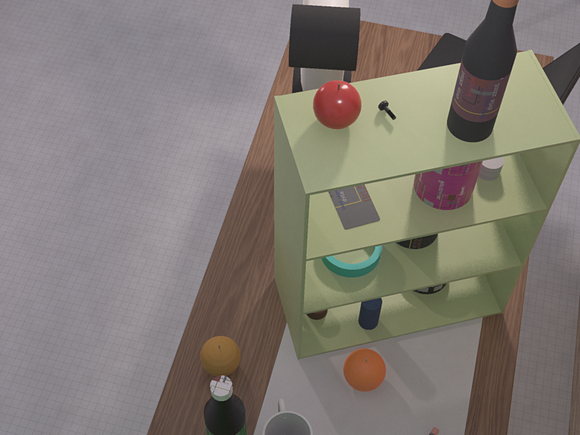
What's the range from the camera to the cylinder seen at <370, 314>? approx. 1459 mm
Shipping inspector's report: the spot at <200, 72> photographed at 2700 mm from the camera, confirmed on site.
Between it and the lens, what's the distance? 2700 mm
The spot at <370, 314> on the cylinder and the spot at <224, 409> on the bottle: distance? approx. 330 mm
